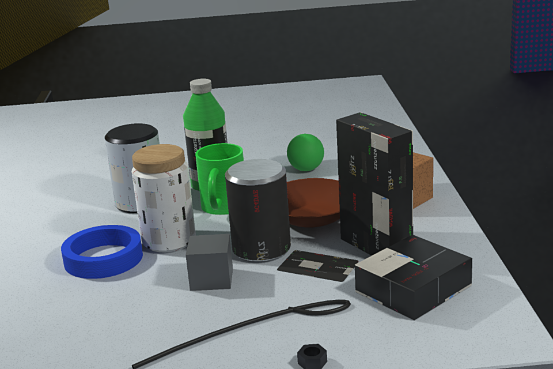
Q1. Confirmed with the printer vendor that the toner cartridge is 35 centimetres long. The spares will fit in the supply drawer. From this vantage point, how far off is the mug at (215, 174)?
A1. 115 centimetres

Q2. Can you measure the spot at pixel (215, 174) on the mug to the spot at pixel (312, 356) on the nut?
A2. 36.9 centimetres

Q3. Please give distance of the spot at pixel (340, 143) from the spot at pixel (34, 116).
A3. 81.1 centimetres

